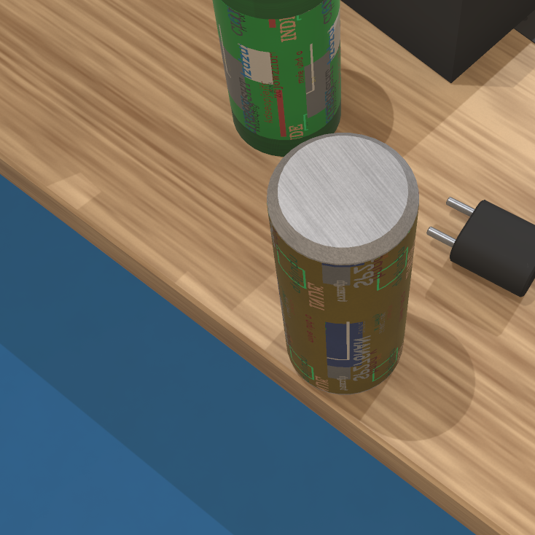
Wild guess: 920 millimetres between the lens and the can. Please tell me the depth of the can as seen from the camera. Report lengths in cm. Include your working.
Real size ~ 5.0 cm
Opposite edges: (275, 263), (412, 263)
Size in the image = 412 - 275 = 137 px
Focal length ~ 1060 px
Depth = focal length * real size / size in the image = 1060 * 5.0 / 137 = 38.7 cm
